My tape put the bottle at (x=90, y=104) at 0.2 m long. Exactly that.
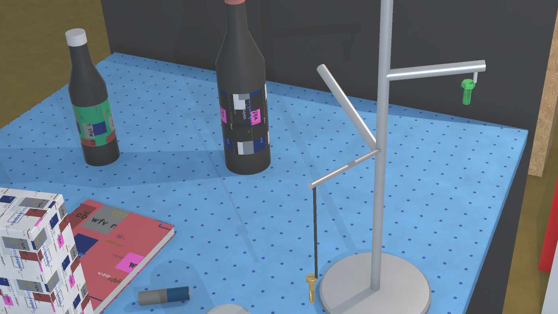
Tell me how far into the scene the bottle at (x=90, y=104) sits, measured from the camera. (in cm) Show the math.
True size ≈ 20.0 cm, as given
Edges: (73, 28), (105, 165)
Apparent size = √((105 - 73)² + (165 - 28)²) = 141 px
Focal length ≈ 710 px
Depth = focal length × true size / apparent size = 710 × 20.0 / 141 = 100.7 cm
